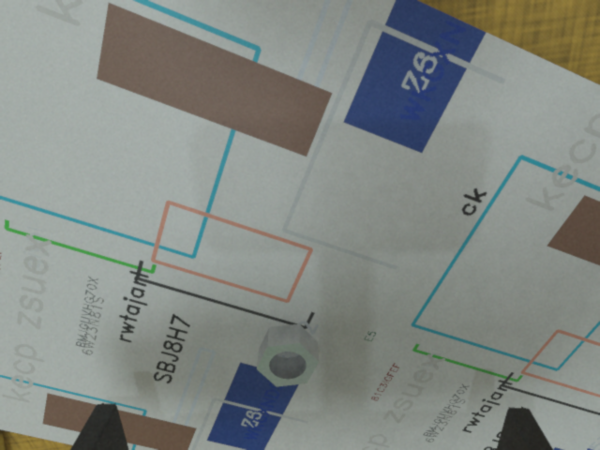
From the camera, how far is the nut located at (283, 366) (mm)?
It's about 126mm away.

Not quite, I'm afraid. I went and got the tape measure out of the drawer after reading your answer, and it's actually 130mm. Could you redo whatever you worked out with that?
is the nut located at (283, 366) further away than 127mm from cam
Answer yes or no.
Yes.

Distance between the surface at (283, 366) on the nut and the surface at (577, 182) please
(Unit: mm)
I get 99mm.

